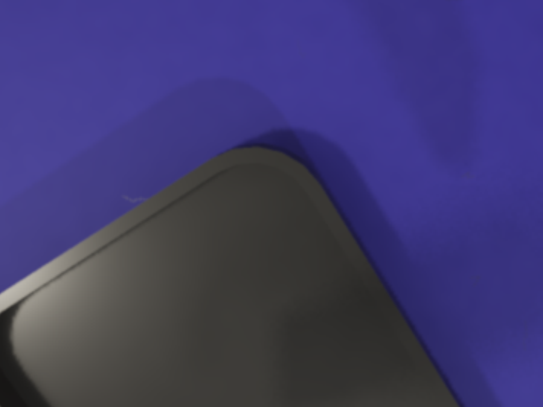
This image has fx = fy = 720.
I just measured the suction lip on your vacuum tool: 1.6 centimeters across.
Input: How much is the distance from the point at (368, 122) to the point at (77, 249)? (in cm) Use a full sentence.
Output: Taking depth into account, the point at (368, 122) and the point at (77, 249) are 6.2 cm apart.
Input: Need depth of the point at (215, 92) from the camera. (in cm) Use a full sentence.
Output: The point at (215, 92) has a depth from the camera of 14.5 cm.
